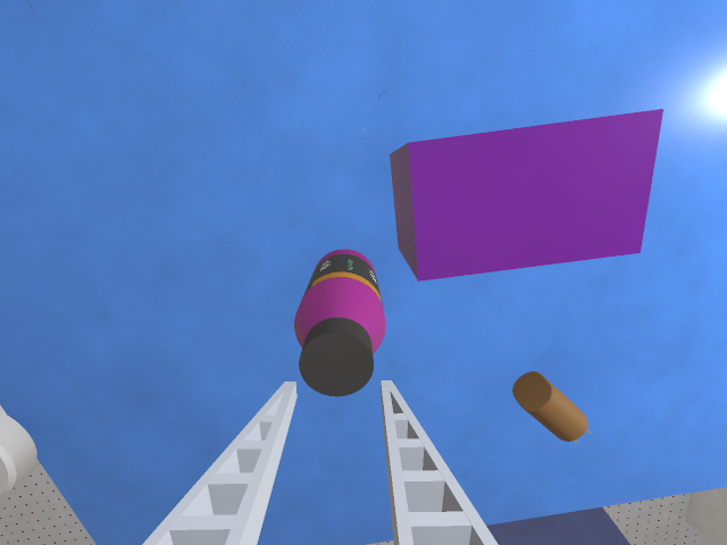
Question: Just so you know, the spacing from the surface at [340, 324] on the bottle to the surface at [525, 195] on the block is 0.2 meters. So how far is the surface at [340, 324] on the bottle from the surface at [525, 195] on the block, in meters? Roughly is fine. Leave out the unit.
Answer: 0.2

